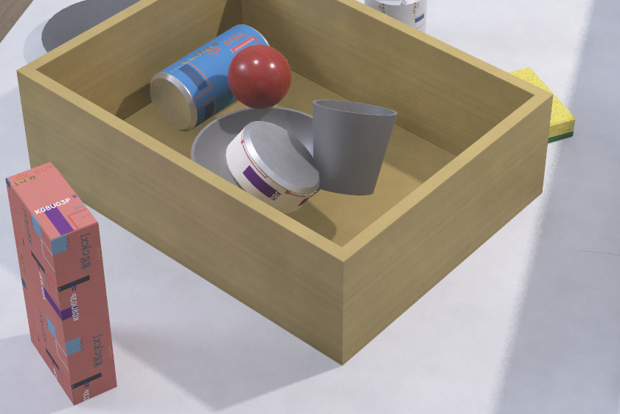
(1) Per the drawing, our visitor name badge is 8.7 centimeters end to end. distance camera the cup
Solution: 138.1 centimeters
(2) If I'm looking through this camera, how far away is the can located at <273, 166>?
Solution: 134.5 centimeters
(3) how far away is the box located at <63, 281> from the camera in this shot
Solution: 119 centimeters
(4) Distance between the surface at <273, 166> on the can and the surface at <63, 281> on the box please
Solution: 23 centimeters
